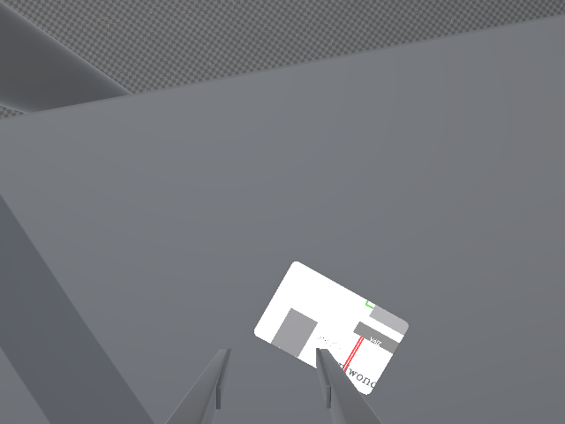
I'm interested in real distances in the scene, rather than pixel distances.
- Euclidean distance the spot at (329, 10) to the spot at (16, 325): 82.8 centimeters
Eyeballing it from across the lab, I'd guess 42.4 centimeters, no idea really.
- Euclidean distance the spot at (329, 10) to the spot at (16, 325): 82.8 centimeters
